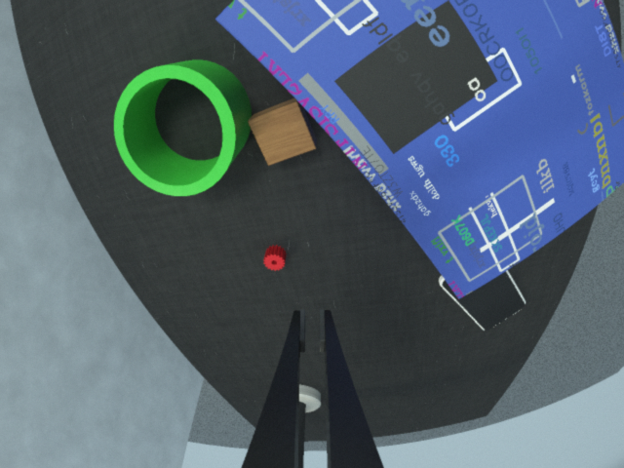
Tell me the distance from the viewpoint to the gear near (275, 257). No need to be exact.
0.27 m.
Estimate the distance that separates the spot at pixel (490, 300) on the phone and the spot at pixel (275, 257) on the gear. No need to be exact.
0.26 m.
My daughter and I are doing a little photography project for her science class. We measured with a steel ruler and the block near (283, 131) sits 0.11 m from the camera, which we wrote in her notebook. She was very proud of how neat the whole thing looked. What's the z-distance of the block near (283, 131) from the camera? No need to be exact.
0.11 m.
